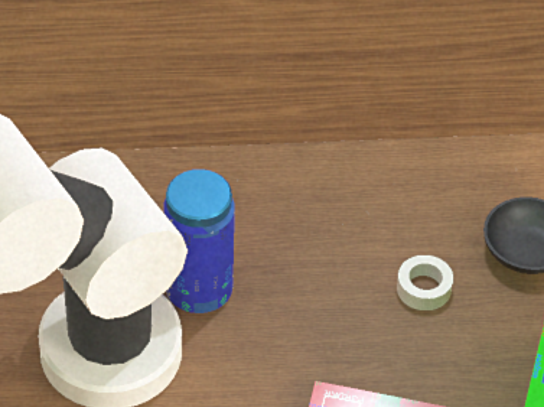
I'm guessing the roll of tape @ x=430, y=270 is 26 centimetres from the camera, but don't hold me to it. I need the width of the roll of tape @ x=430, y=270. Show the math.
Depth ≈ 188.1 cm
Edge pixels: (397, 282), (452, 282)
Size in pixels = 452 - 397 = 55 px
Focal length ≈ 2000 px
True size = depth * size in pixels / focal length = 188.1 * 55 / 2000 = 5.2 cm
